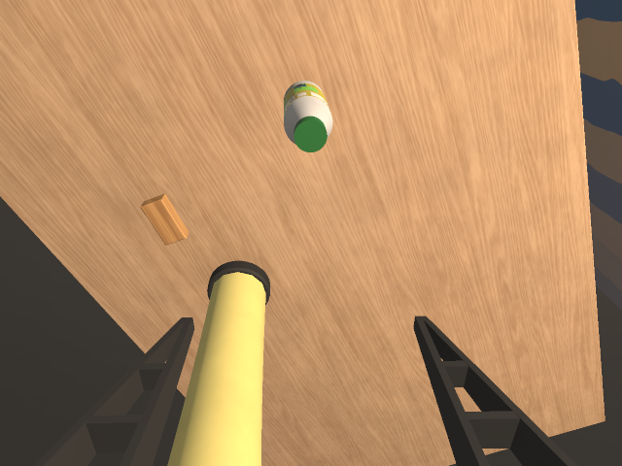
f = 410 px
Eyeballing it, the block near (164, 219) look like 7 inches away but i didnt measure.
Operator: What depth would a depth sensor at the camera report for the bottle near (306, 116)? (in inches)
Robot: ~15 inches
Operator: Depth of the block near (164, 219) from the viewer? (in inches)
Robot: ~20.9 inches
